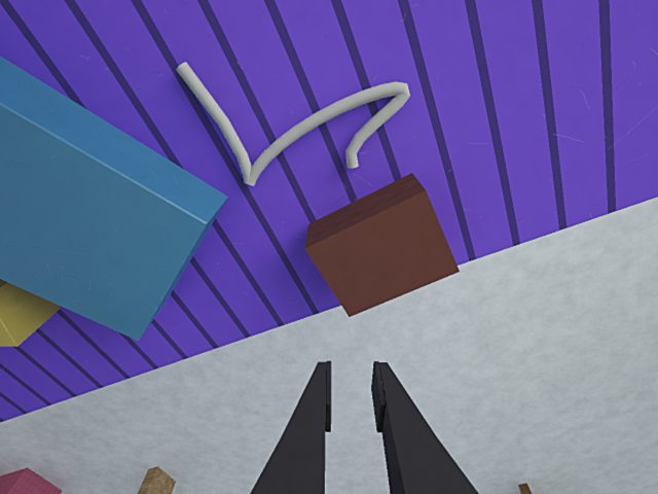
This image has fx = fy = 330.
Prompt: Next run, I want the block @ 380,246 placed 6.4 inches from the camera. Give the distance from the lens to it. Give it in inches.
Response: roughly 7.7 inches

